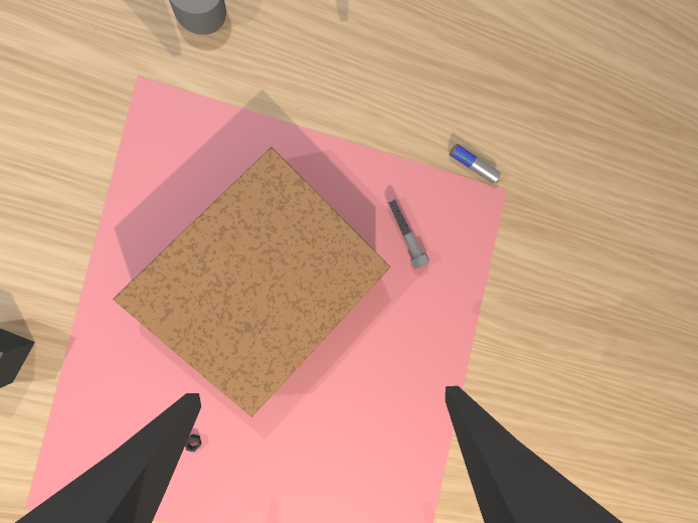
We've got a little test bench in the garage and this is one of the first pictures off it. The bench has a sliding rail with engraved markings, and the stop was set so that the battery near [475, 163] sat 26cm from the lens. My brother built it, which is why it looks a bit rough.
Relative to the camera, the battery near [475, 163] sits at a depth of 26cm.
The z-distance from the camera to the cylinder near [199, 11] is 21cm.
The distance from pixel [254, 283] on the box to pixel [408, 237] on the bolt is 11cm.
